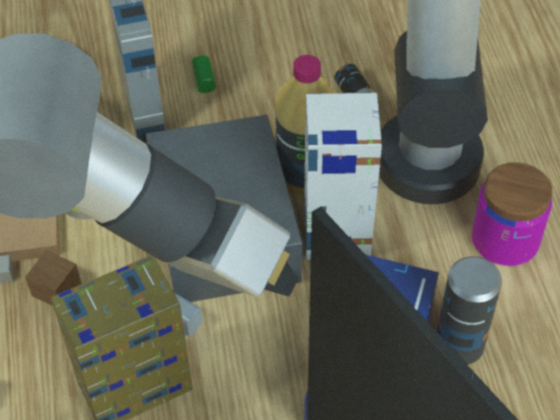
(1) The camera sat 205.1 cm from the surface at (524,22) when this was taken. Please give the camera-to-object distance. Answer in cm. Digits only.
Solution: 205.1
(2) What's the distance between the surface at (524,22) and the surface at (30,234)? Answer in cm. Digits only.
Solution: 94.9
